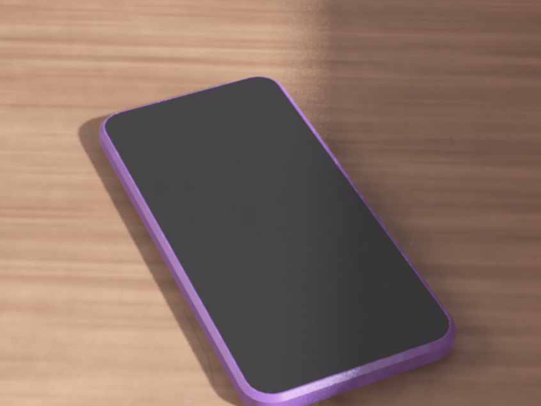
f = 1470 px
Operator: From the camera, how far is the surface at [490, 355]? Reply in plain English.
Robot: Approximately 43.5 cm.
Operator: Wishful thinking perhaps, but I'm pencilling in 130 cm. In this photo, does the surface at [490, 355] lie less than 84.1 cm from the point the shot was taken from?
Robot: yes
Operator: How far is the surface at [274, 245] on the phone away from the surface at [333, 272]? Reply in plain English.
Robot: About 2.2 cm.
